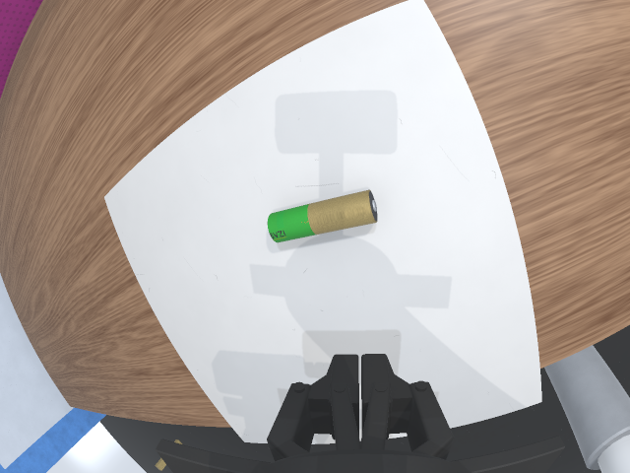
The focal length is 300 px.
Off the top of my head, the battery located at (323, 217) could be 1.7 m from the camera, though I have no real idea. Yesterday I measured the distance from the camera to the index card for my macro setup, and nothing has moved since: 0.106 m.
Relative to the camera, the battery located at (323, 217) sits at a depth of 0.183 m.
